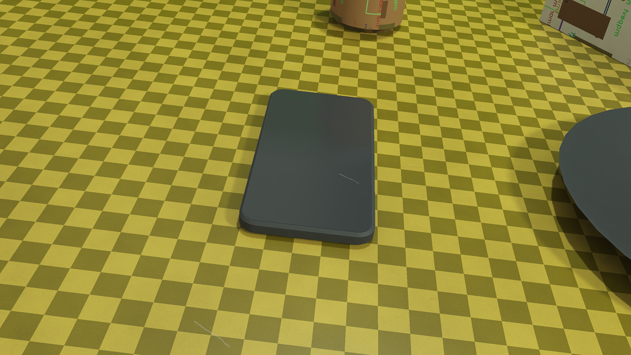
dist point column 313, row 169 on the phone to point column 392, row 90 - 13.5 cm
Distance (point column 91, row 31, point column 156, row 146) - 17.5 cm
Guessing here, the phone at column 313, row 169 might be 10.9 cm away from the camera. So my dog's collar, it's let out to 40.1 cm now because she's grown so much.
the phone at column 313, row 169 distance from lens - 36.7 cm
